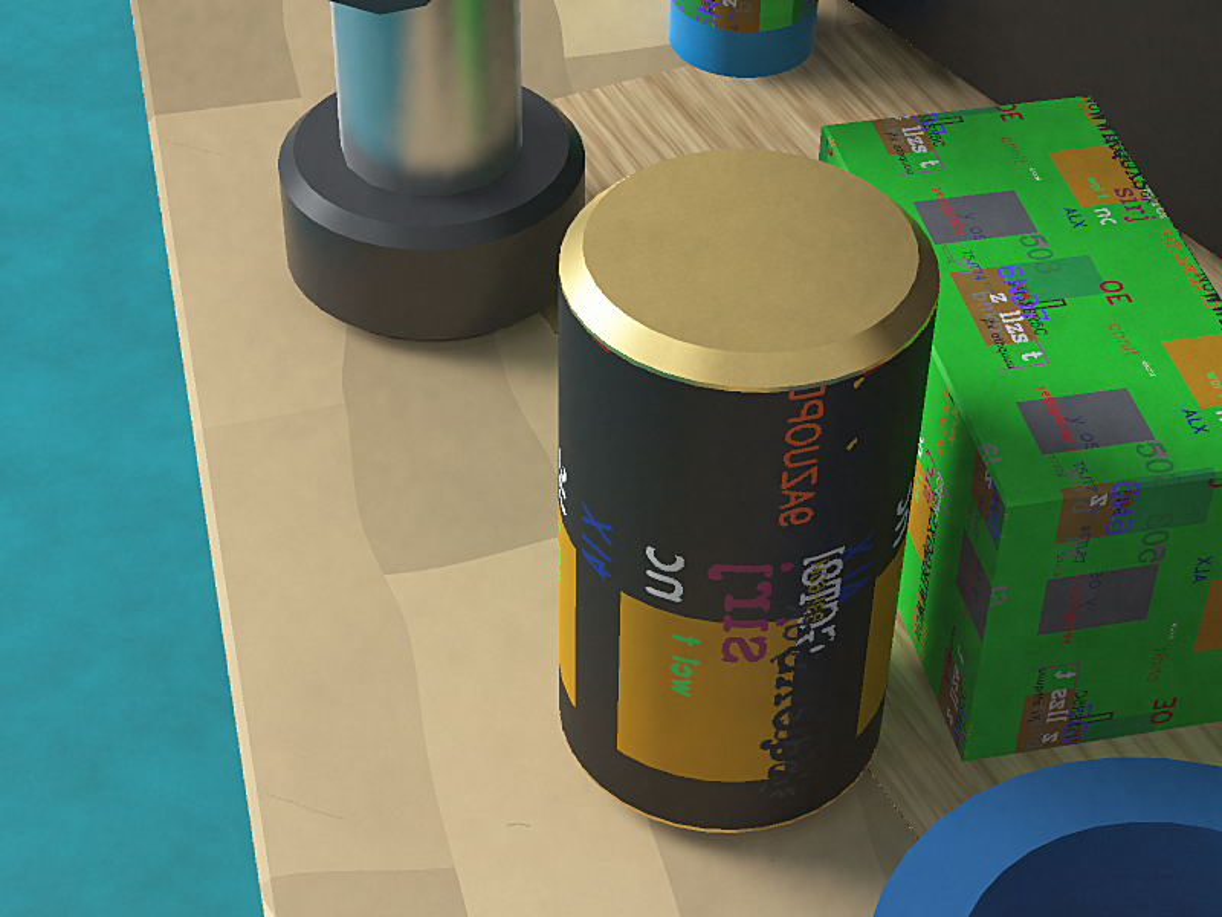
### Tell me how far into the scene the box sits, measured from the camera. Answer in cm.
45.5 cm

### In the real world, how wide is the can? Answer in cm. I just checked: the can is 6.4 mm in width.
About 6.4 cm, going by the photo. Is 6.4 mm a typo?

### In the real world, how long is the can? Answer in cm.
13.2 cm

